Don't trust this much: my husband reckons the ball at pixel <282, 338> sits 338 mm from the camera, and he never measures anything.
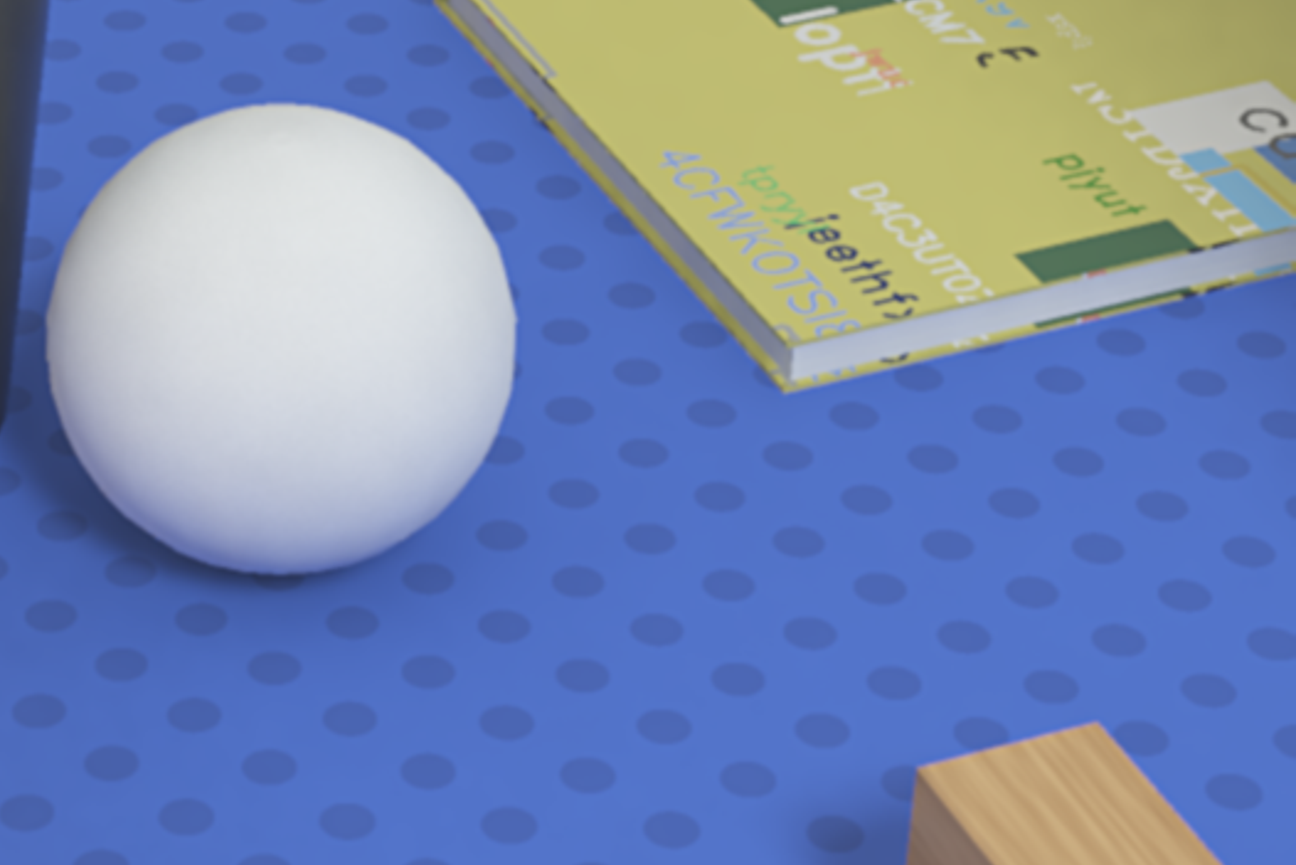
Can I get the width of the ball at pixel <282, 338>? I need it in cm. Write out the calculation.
Depth: about 57.7 cm
Opposite edges: (48, 338), (513, 338)
Size in pixels = 513 - 48 = 465 px
Focal length: about 4140 px
True size = depth * size in pixels / focal length = 57.7 * 465 / 4140 = 6.5 cm
